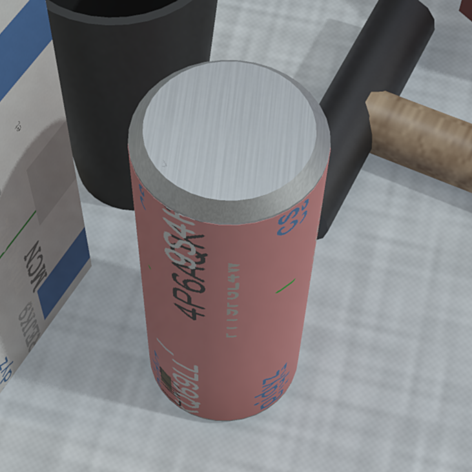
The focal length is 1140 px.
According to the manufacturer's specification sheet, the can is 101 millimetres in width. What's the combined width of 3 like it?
303 millimetres
